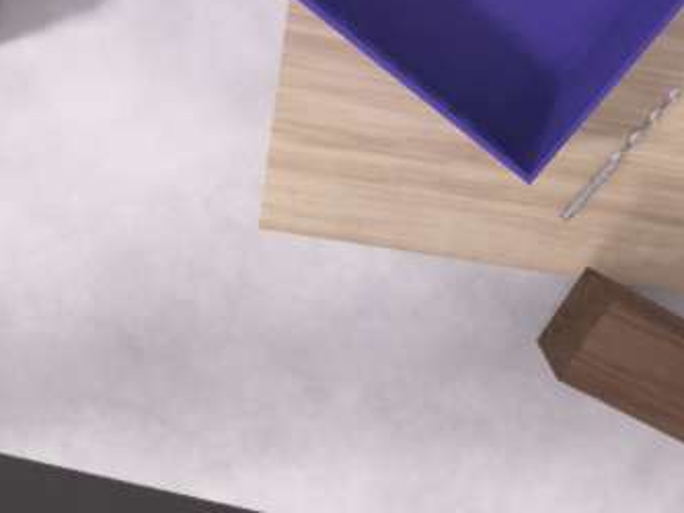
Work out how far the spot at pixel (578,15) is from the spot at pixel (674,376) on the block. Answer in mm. About 134 millimetres
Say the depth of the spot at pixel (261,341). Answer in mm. About 361 millimetres
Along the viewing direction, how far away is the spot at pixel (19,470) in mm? About 1075 millimetres
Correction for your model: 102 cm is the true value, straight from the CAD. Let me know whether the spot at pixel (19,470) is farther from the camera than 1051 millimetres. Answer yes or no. No
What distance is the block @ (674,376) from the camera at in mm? About 310 millimetres
